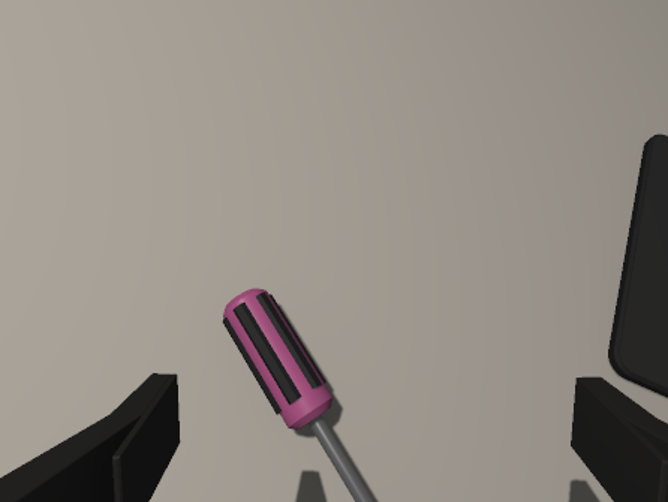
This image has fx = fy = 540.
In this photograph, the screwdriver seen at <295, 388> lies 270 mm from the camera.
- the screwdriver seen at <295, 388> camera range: 270 mm.
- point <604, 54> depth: 428 mm.
